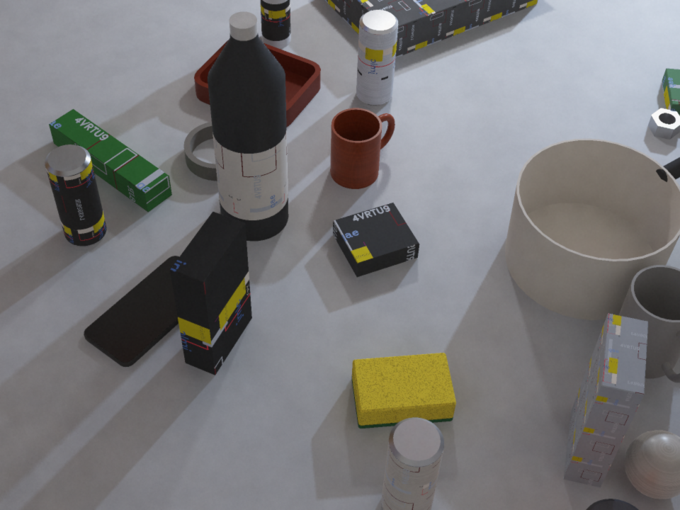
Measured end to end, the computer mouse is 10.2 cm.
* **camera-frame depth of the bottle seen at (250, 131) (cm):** 114.8
